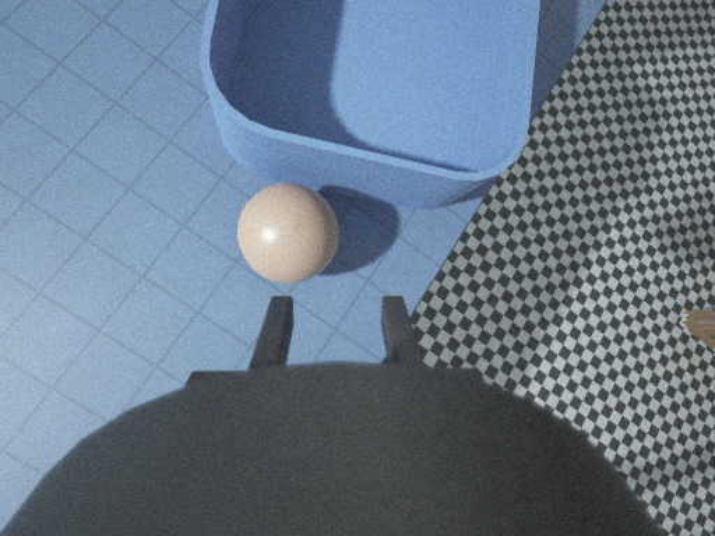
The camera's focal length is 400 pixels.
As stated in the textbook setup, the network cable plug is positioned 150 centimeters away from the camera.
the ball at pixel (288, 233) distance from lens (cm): 23.3
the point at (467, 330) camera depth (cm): 132.6
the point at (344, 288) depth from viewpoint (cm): 30.4
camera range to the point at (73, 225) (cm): 26.9
